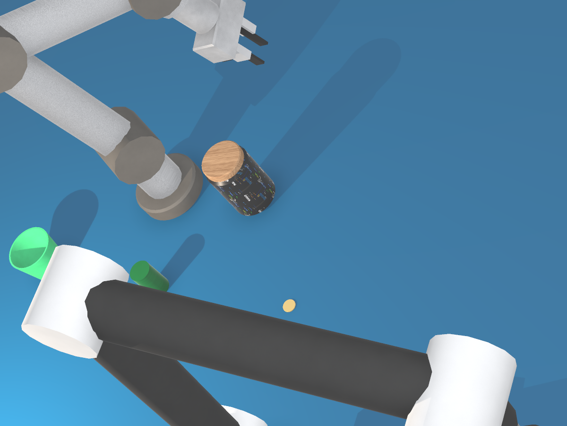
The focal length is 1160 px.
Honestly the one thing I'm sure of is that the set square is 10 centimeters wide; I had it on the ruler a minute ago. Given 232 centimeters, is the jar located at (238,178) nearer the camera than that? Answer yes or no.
Yes
